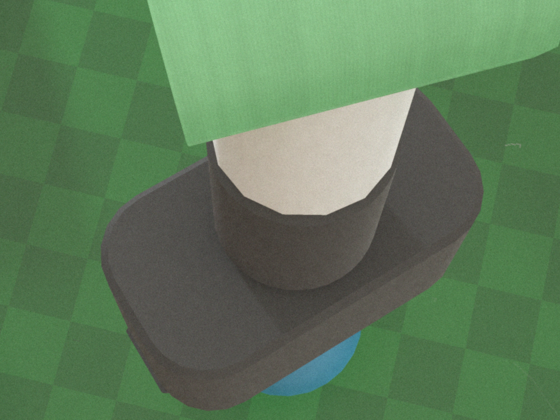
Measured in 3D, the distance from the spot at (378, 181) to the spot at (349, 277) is 5 cm.
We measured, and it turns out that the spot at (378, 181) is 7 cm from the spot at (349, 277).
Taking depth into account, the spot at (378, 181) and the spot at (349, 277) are 7 cm apart.
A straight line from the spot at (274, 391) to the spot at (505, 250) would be 22 cm long.
